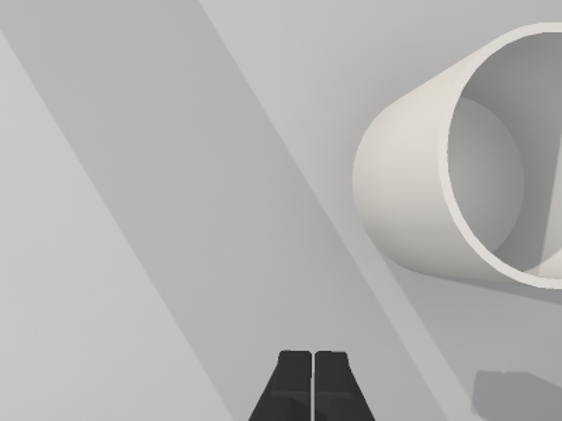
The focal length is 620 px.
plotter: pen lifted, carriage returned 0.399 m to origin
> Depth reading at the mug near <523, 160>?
Approximately 0.269 m.
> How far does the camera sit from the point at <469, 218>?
Roughly 0.264 m from the viewpoint.
